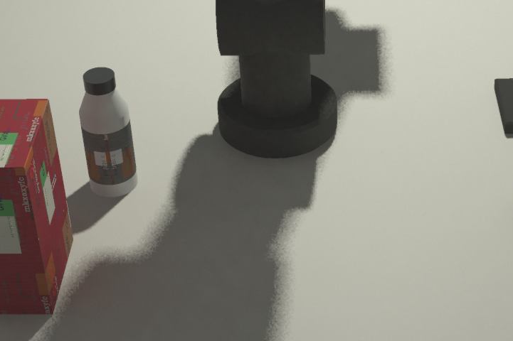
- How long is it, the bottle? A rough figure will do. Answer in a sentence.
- The true length of the bottle, not its pixel size, is 13 cm.
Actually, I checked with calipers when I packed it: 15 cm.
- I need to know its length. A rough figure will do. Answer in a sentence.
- Along its longest axis, the bottle measures 15 cm.
